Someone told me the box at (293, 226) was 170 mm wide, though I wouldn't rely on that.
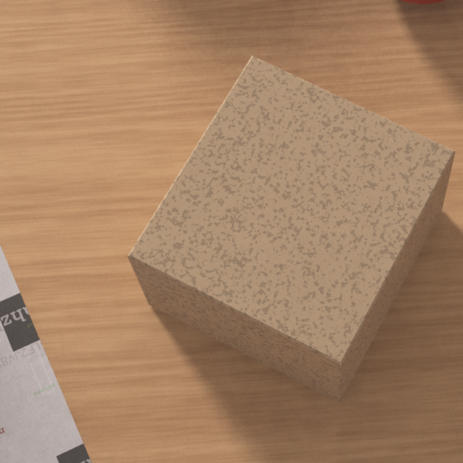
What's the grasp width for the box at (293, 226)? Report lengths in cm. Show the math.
Depth ≈ 54.2 cm
Edges: (183, 167), (404, 280)
Size in the image = √((404 − 183)² + (280 − 167)²) = 248 px
Focal length ≈ 1230 px
Actual size = depth × size in the image / focal length = 54.2 × 248 / 1230 = 10.9 cm
